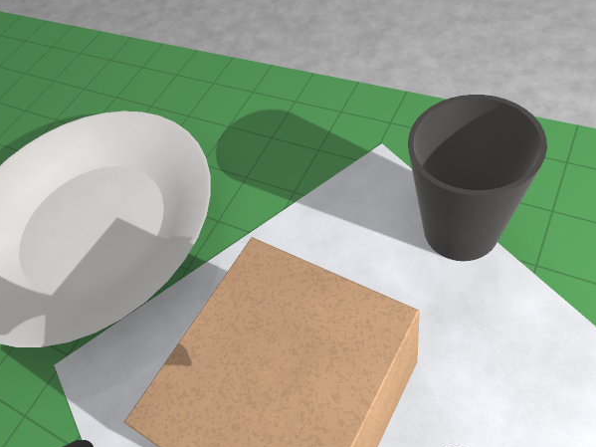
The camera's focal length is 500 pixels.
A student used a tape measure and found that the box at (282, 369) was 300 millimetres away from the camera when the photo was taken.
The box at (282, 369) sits 300 millimetres from the camera.
